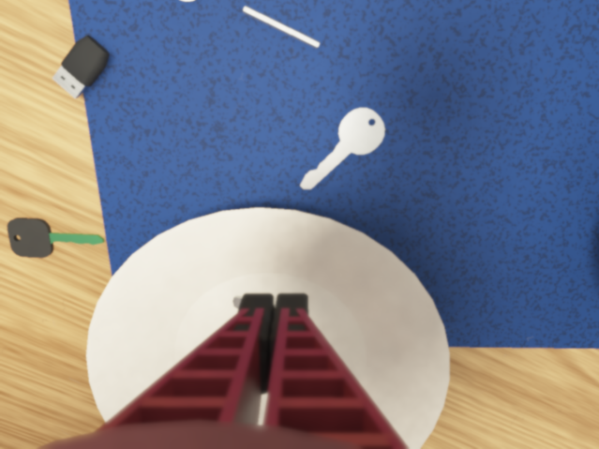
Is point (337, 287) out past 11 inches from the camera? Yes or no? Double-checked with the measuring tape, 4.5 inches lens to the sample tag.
no
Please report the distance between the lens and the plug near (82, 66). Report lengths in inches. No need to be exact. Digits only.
8
